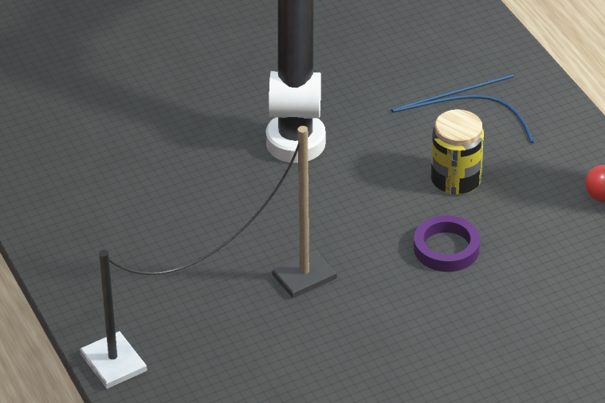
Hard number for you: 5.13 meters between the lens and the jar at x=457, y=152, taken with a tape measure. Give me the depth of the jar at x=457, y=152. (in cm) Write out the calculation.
Depth ≈ 513.0 cm (your figure)
No estimate is needed, so the answer is 513.0 cm.
